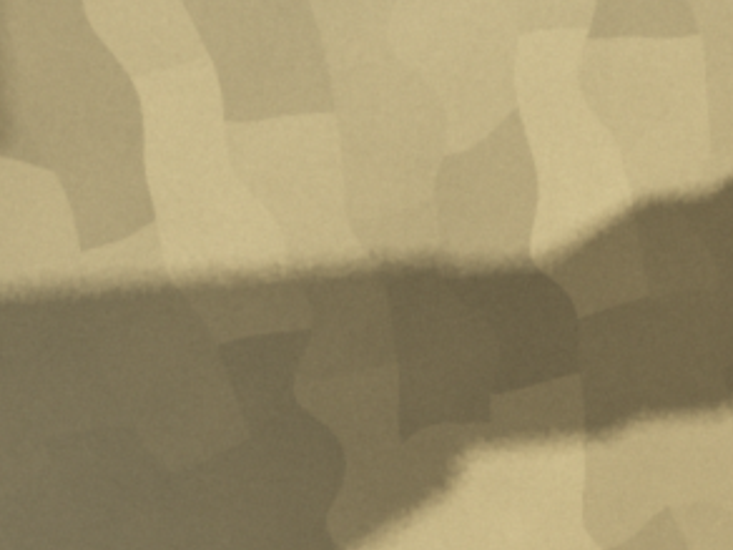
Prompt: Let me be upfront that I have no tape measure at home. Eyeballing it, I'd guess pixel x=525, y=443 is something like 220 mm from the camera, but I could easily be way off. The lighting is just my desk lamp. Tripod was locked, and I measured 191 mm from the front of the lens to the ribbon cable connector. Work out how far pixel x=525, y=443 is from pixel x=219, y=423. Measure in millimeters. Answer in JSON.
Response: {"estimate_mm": 40}

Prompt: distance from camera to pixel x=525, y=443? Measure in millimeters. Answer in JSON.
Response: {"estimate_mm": 183}

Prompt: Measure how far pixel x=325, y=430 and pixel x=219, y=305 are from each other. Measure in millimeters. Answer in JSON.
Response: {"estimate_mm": 23}

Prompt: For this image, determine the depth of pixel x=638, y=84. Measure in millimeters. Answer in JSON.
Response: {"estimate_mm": 162}

